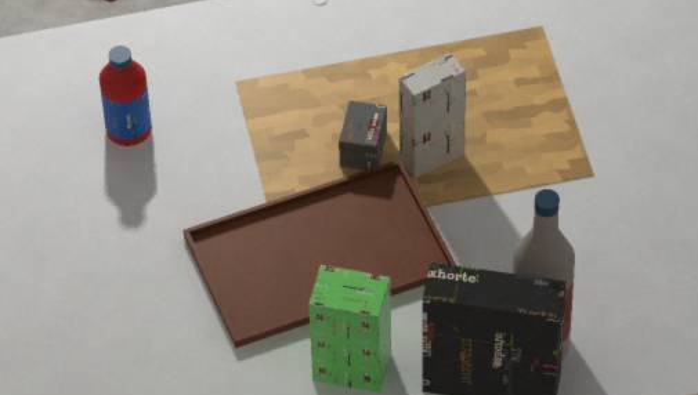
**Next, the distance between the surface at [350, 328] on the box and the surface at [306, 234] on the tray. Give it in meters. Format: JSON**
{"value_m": 0.3}

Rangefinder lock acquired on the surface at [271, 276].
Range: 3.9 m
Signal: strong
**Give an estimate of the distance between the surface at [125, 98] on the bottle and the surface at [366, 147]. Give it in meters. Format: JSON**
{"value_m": 0.3}

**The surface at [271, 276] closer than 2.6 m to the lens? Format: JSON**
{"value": false}

